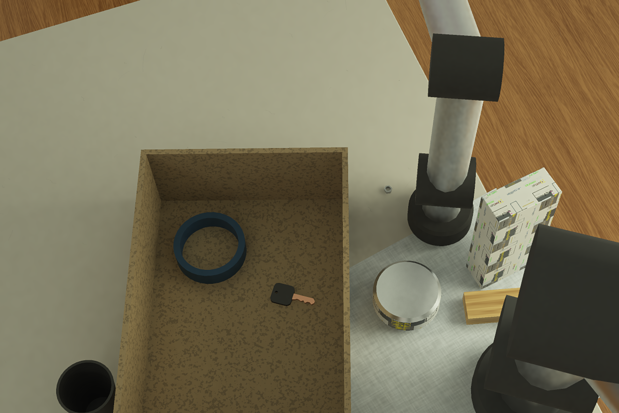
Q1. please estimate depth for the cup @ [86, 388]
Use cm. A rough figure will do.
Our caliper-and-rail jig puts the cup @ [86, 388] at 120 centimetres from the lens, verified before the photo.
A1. That's 120 centimetres.

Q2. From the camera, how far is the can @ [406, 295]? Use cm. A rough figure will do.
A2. Depth: 125 centimetres.

